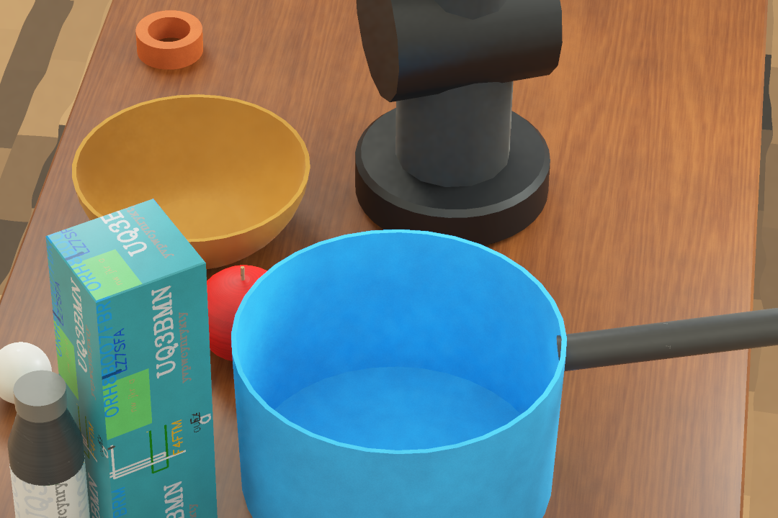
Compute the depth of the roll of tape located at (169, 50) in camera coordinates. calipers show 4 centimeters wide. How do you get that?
True span = 4.0 cm (as stated)
Edge pixels: (136, 42), (202, 37)
Span in pixels = √((202 - 136)² + (42 - 37)²) = 66 px
Focal length ≈ 2670 px
Distance = focal length × true span / span in pixels = 2670 × 4.0 / 66 = 161.8 cm
